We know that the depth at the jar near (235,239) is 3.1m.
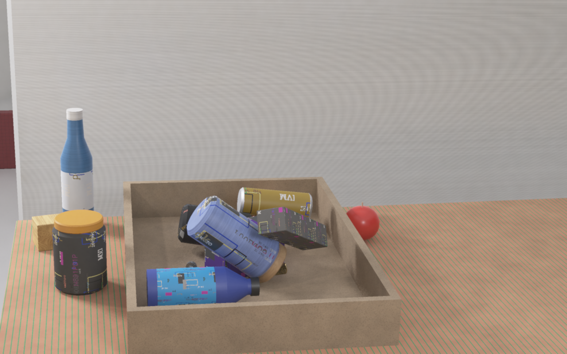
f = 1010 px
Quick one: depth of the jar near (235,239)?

3.1m

